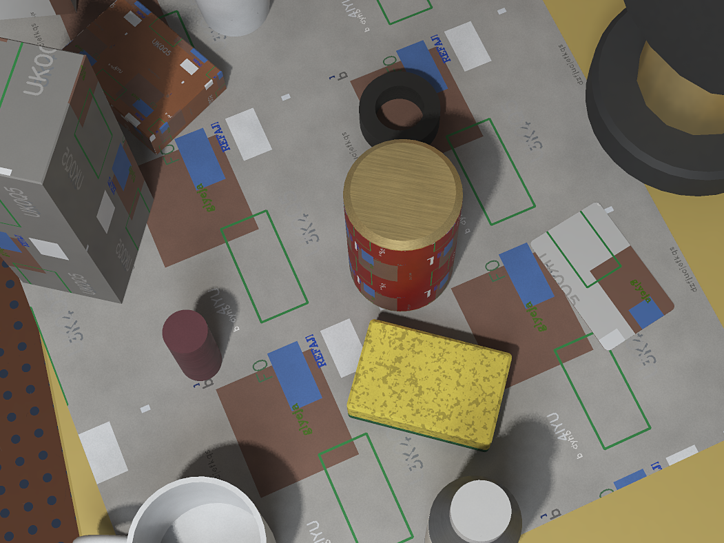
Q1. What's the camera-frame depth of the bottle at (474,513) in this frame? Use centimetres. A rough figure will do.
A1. 63 cm

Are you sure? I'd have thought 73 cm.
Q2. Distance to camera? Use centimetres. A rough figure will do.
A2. 63 cm

